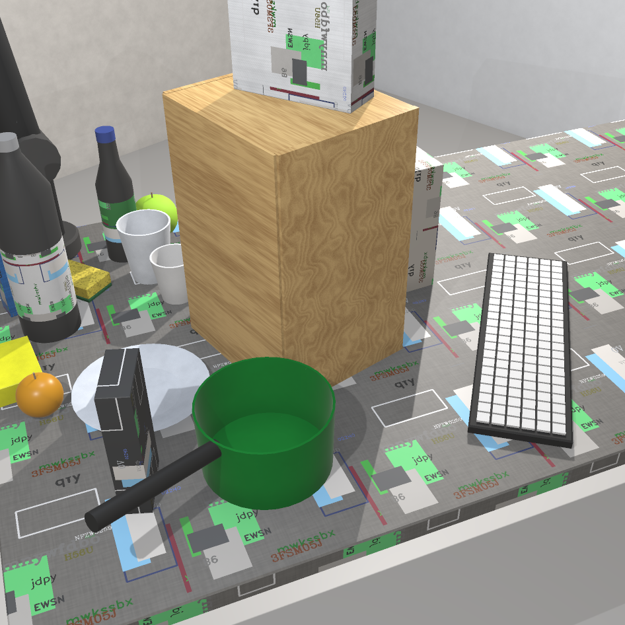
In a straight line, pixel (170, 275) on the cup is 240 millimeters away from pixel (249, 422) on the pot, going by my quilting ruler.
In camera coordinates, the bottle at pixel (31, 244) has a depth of 870 millimeters.
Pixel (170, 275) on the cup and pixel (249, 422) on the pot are 240 millimeters apart.
